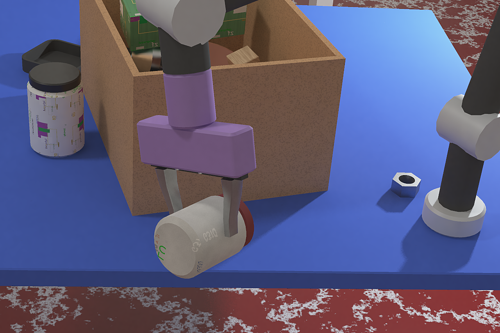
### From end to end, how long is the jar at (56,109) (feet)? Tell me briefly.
0.5 feet, roughly.

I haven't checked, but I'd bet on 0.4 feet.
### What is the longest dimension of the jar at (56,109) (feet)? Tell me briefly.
0.5 feet, roughly.

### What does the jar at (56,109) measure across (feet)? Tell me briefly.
Around 0.3 feet across.

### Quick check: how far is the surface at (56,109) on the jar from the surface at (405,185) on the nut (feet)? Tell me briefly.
1.7 feet or so.

